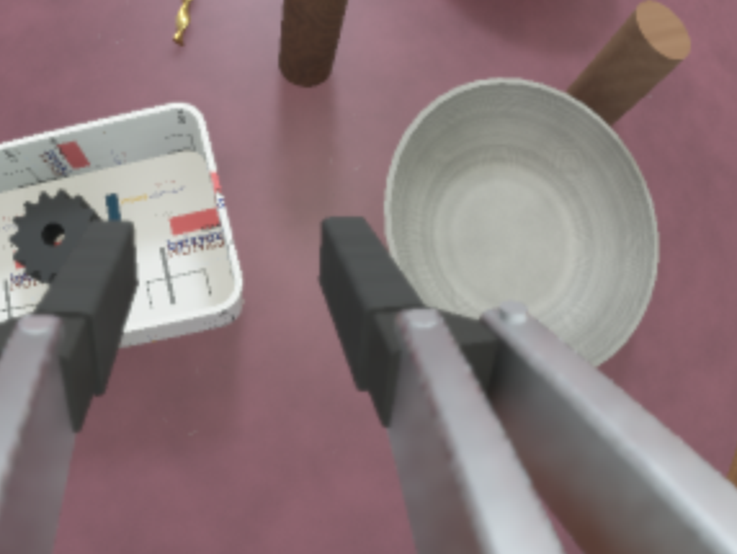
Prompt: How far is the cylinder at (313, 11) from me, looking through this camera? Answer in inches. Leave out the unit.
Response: 9.2

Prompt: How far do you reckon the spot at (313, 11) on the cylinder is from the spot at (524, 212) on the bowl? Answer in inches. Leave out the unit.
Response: 6.2

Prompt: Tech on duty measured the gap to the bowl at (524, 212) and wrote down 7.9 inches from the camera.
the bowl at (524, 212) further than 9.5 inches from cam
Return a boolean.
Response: false

